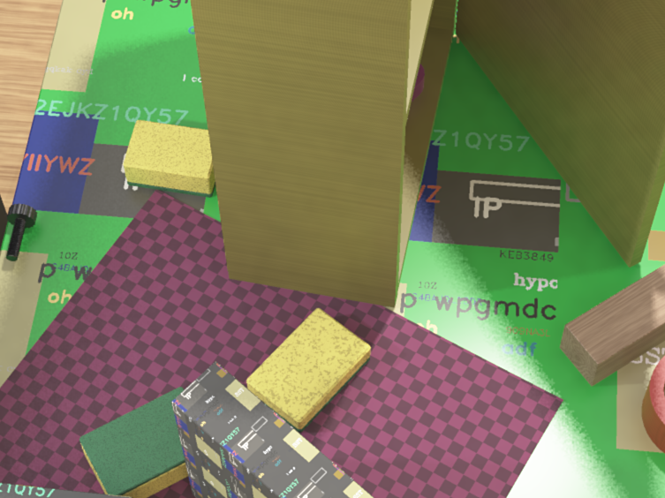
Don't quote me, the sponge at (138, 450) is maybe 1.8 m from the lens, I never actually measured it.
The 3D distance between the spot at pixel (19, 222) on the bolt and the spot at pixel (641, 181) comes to 0.6 m.
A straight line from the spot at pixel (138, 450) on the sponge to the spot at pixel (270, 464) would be 0.2 m long.
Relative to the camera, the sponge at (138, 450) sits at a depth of 1.4 m.
